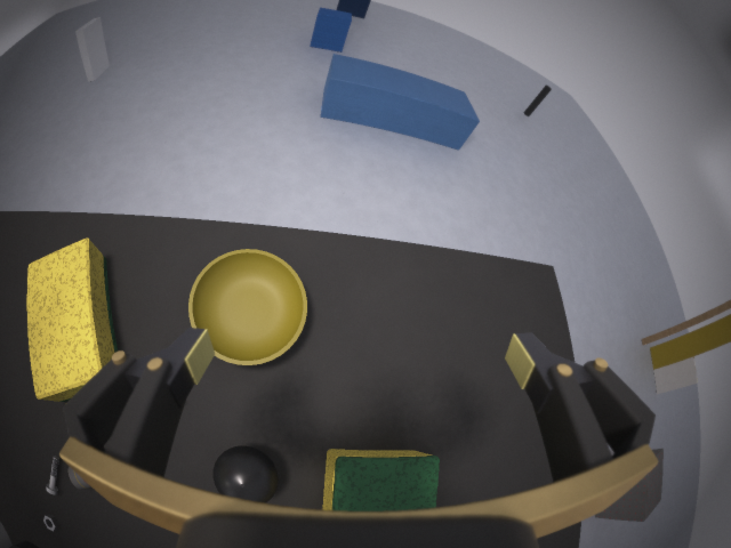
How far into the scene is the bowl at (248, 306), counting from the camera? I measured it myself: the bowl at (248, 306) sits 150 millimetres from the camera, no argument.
150 millimetres
